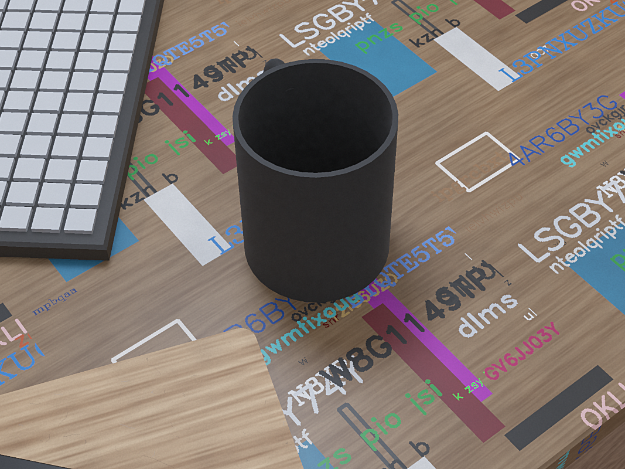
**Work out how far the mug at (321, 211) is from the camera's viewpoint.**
55.7 centimetres.

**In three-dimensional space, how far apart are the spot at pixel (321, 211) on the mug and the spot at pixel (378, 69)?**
20.8 centimetres.

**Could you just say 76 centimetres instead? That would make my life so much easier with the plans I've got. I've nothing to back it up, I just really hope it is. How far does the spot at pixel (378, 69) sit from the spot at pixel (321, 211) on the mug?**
20.8 centimetres.

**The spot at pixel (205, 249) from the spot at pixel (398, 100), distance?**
16.9 centimetres.

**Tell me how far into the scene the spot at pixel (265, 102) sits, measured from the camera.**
59.5 centimetres.

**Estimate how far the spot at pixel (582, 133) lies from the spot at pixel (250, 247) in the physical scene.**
23.1 centimetres.

